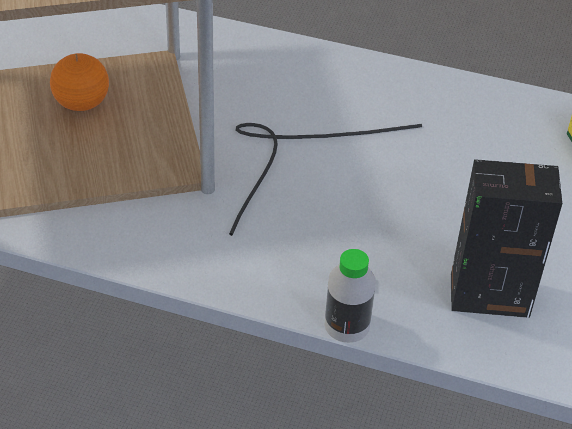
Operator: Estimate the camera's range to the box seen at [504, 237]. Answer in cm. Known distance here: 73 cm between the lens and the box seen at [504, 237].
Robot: 73 cm.
